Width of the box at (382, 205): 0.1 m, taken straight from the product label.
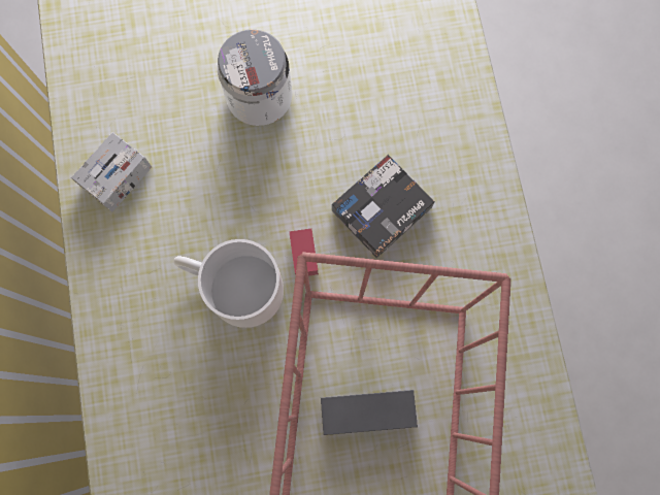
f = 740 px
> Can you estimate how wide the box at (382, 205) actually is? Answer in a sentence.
The span of the box at (382, 205) from edge to edge is 0.1 m.
